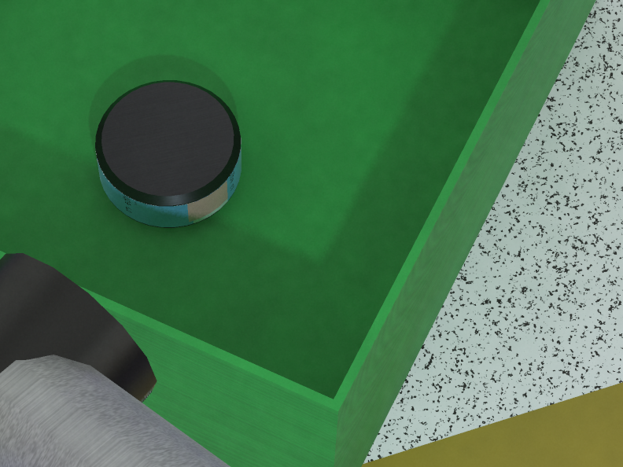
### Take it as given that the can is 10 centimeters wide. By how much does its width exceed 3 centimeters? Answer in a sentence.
That comes to 7 centimeters.

